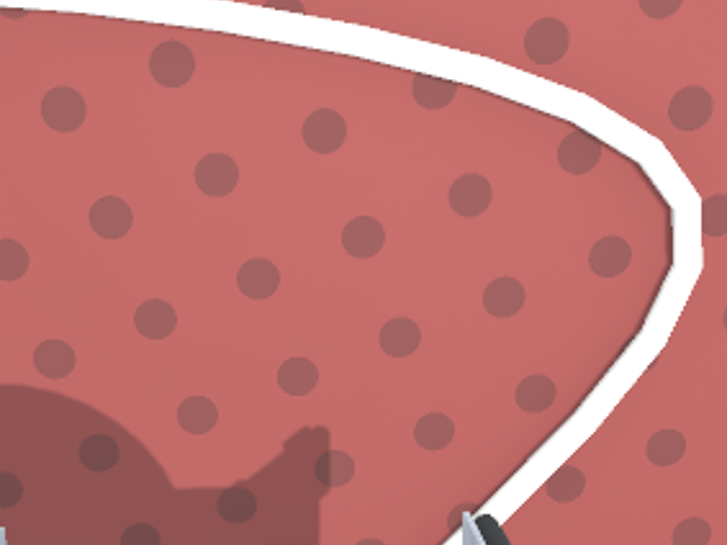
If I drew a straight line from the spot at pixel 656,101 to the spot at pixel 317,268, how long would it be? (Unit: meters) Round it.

0.07 m.

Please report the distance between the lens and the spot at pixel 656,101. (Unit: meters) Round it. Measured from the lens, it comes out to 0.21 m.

0.21 m.

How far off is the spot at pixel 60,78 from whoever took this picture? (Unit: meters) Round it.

0.19 m.

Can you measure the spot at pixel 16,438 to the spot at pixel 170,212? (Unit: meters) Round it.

0.06 m.

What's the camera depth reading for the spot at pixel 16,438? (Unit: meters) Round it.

0.21 m.

